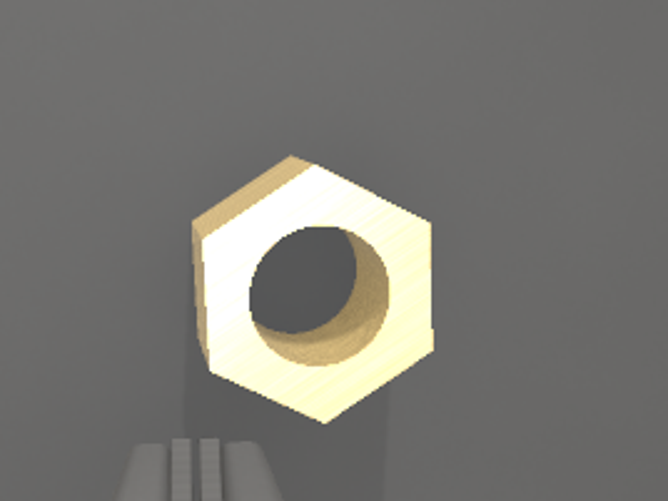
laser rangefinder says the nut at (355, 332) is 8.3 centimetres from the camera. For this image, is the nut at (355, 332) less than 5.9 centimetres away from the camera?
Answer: no
